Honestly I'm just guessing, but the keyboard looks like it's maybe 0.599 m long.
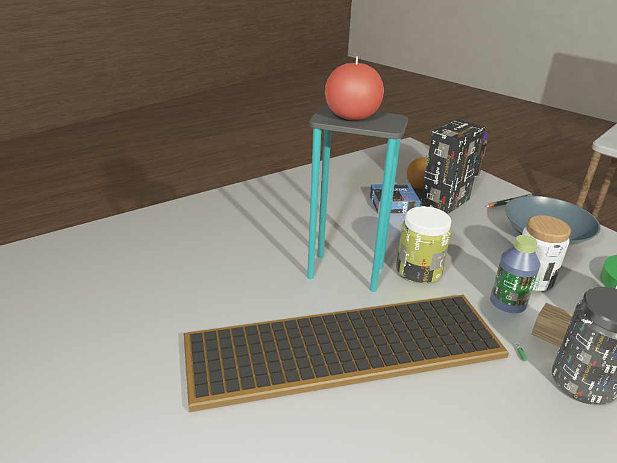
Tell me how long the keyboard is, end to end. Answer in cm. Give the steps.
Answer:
Depth ≈ 72.0 cm
Endpoints: (186, 372), (485, 322)
Apparent size = sqrt((485 - 186)^2 + (372 - 322)^2) = 303 px
Focal length ≈ 520 px
True size = depth * apparent size / focal length = 72.0 * 303 / 520 = 42.0 cm
